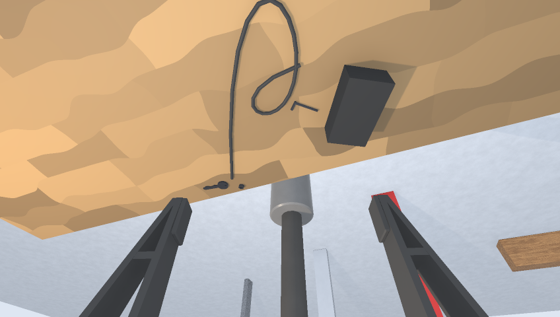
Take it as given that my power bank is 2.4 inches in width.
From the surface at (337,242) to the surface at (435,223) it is 30 inches.
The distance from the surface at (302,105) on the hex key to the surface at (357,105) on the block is 3 inches.
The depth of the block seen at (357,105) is 13 inches.
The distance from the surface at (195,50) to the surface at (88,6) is 5 inches.
